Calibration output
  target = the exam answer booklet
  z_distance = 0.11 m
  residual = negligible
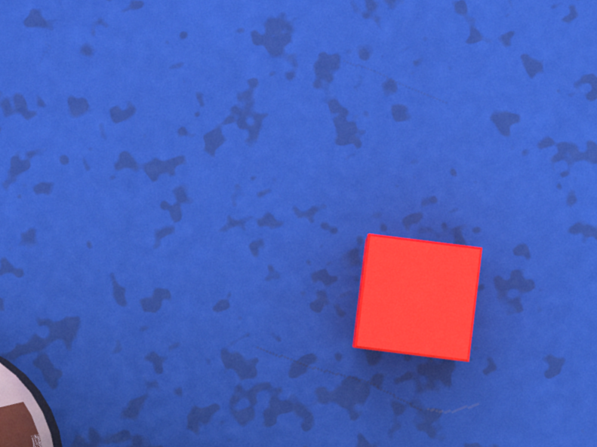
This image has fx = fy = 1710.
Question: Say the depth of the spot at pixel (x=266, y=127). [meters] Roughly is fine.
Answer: 0.46 m

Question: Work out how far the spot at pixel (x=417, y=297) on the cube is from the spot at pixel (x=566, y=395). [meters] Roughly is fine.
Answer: 0.06 m

